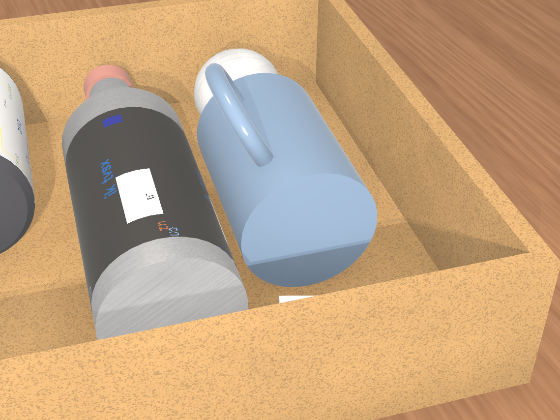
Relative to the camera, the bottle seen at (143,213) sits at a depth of 40 cm.
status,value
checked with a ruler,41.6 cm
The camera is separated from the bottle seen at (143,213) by 41.6 cm.
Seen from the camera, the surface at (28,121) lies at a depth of 60.8 cm.
